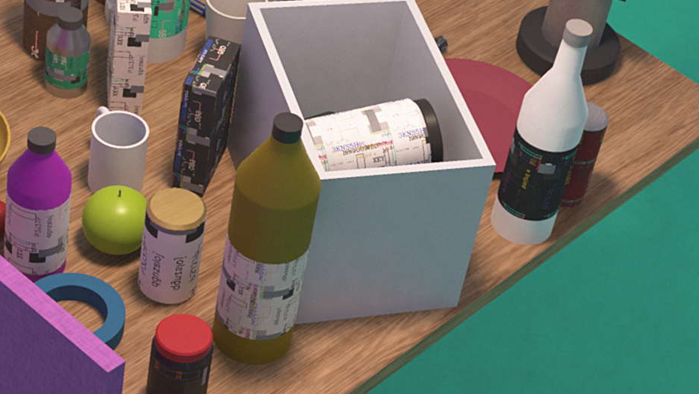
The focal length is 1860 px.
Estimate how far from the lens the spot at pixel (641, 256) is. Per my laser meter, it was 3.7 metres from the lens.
3.7 metres.
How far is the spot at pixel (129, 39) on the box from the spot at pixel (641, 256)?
Approx. 1.64 metres.
